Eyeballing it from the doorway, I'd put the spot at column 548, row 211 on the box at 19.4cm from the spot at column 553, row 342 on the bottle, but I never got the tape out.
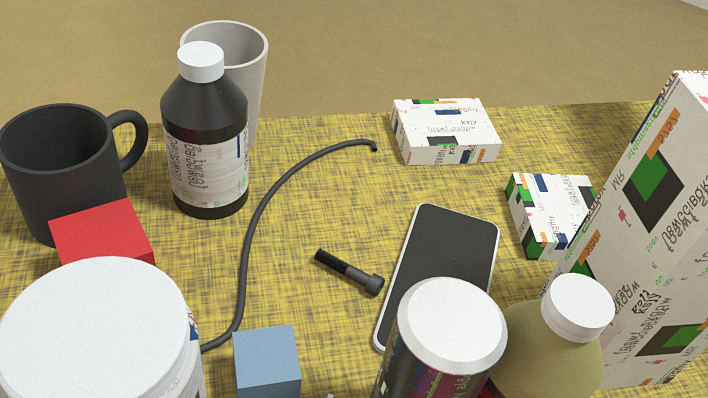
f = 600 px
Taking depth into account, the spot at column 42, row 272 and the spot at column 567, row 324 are 35.4cm apart.
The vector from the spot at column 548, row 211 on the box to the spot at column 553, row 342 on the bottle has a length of 22.9cm.
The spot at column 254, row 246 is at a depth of 46.3cm.
